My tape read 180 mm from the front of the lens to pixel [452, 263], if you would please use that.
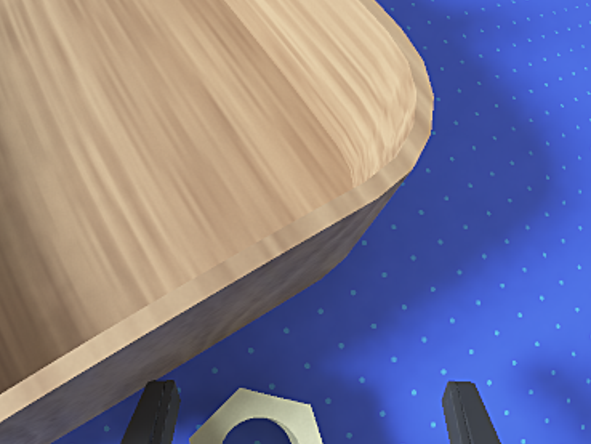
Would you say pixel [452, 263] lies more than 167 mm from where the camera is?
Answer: Yes
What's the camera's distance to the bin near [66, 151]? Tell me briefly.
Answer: The distance from the camera to the bin near [66, 151] is 171 mm.
